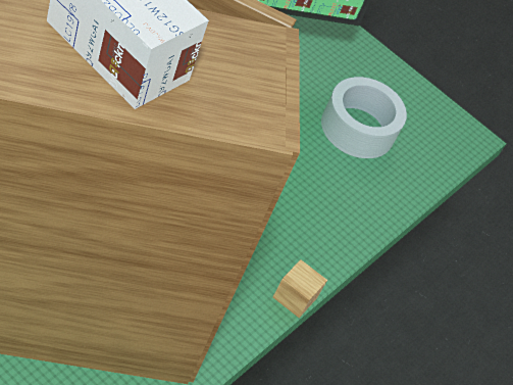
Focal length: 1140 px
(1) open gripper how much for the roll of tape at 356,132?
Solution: In reality, the roll of tape at 356,132 is 102 millimetres wide.
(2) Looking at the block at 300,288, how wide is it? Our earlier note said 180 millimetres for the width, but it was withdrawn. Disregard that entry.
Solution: For the block at 300,288, the width is 45 millimetres.
